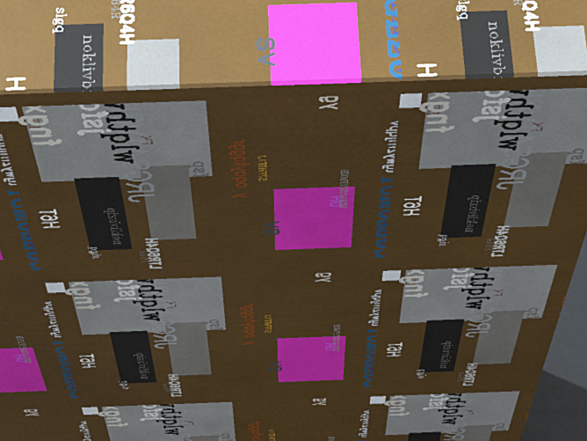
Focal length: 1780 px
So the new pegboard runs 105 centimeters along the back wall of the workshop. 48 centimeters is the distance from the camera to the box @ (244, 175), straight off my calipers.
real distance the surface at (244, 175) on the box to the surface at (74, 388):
15.9 centimeters
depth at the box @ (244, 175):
48 centimeters
